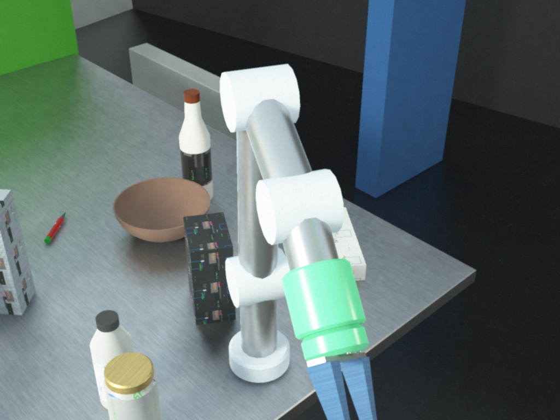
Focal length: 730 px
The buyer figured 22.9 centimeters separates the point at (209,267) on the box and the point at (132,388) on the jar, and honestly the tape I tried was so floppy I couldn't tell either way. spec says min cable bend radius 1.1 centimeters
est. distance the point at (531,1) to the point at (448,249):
126.6 centimeters
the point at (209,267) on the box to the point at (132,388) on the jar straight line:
26.9 centimeters
